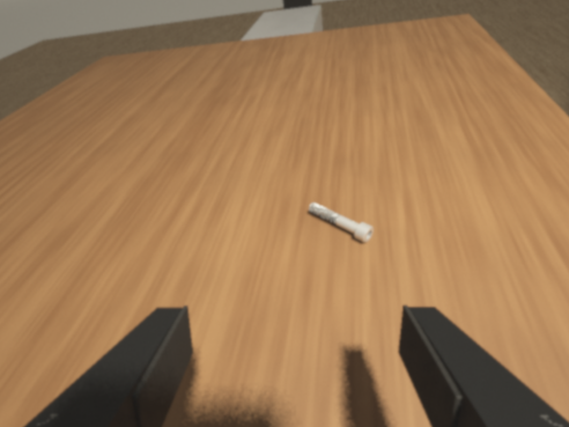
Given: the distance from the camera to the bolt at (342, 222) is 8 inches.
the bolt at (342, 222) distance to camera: 8 inches.
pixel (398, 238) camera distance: 8 inches.
